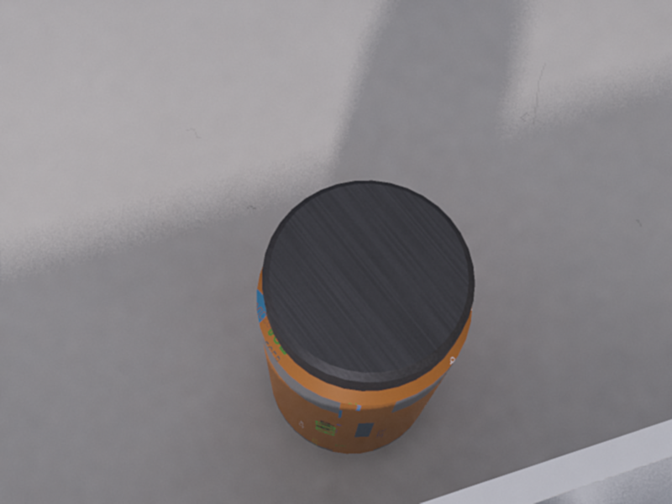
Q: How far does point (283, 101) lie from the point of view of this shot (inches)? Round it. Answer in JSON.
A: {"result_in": 15}
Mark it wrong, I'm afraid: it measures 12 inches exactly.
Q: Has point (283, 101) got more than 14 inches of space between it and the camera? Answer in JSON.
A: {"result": false}
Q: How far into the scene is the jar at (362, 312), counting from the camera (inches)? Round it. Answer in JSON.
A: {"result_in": 7}
